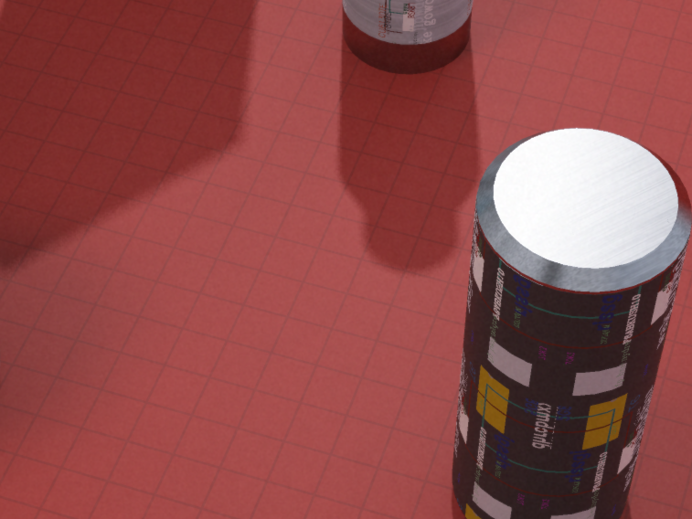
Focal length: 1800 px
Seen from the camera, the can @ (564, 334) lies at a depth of 0.437 m.
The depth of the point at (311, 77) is 0.65 m.
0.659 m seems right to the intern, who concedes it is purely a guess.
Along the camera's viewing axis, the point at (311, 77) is 0.65 m out.
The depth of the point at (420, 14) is 0.628 m.
